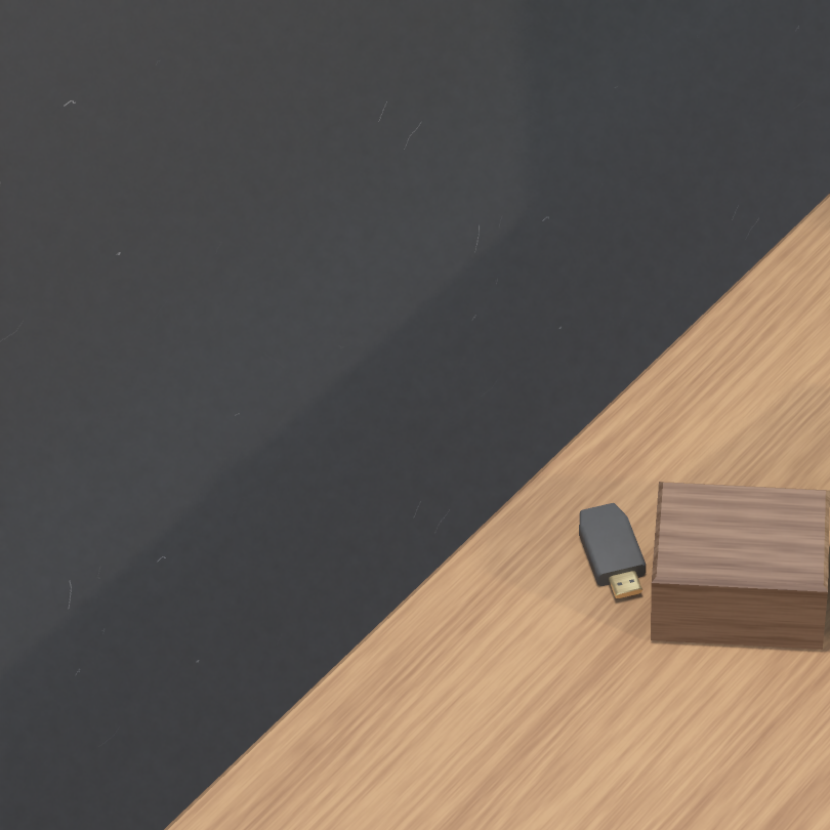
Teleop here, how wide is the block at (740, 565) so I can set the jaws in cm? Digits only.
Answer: 4.8
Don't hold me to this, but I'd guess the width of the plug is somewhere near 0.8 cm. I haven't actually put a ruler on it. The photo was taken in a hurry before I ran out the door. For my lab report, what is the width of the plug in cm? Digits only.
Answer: 1.5
